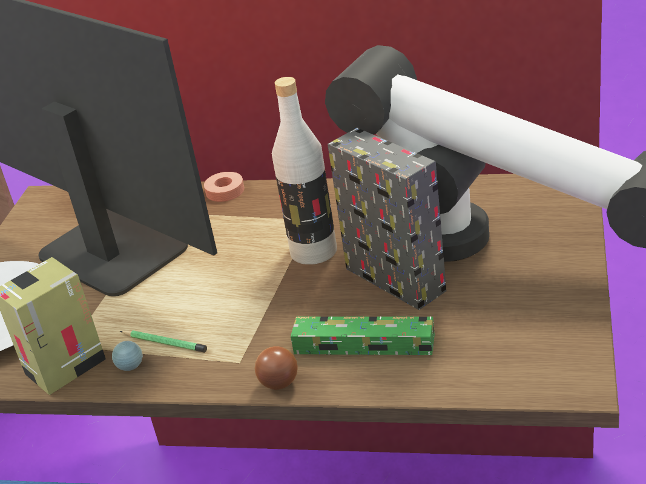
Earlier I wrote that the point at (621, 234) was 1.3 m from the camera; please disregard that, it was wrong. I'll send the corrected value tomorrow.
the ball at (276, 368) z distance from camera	1.4 m
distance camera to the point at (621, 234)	1.46 m
